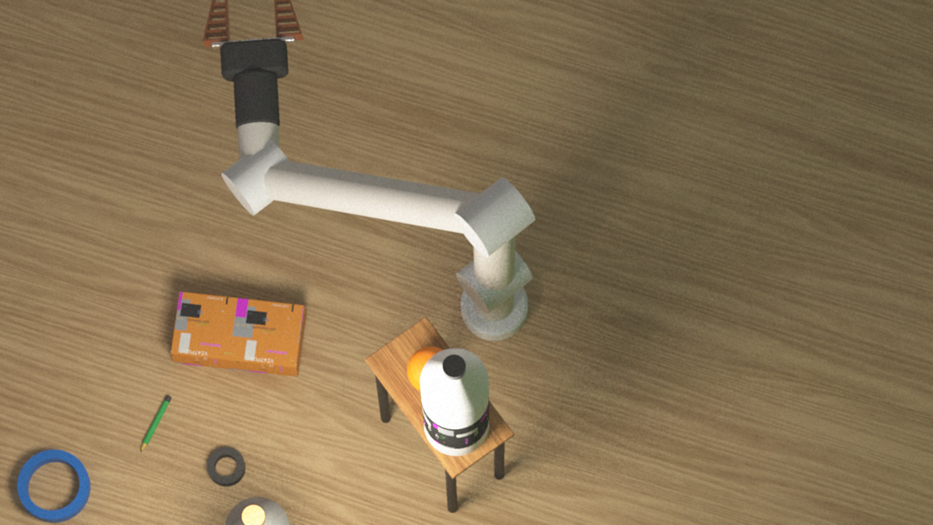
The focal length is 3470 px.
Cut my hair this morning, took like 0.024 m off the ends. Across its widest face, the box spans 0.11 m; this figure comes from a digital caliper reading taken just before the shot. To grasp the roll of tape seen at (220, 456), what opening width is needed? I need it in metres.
0.06 m.
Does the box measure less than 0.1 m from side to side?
No.
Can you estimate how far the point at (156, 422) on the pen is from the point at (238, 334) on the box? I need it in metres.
0.19 m.
